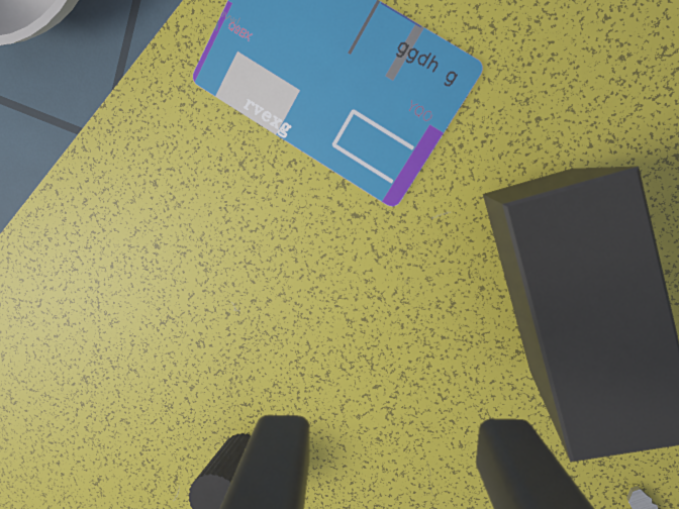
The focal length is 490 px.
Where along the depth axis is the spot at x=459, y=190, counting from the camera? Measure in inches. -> 6.4 inches.
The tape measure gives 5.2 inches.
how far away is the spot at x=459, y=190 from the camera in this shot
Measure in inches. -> 5.2 inches.
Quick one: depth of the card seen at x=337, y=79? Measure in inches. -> 5.2 inches.
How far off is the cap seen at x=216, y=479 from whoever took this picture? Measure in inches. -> 5.4 inches.
